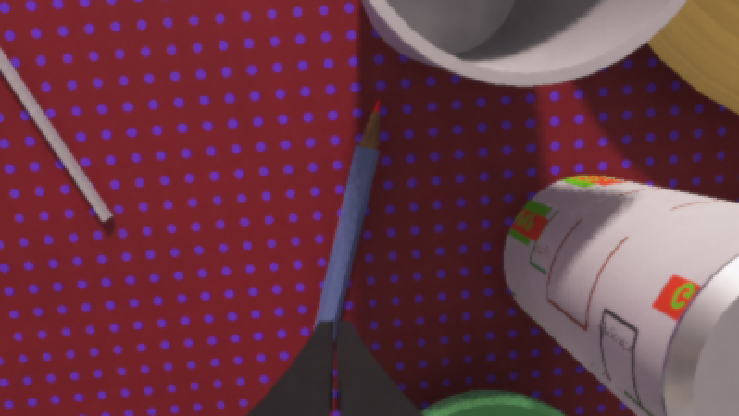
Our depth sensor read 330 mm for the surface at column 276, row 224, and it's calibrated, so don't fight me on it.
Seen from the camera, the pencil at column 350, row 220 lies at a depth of 321 mm.
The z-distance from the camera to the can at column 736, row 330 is 176 mm.
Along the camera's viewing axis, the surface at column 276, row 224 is 330 mm out.
